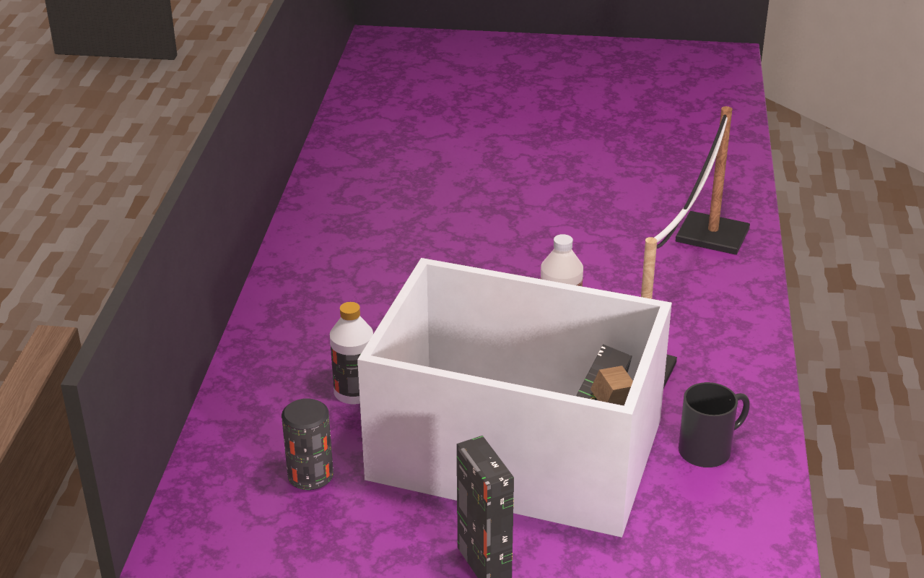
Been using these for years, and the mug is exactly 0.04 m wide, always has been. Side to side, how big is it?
0.04 m.
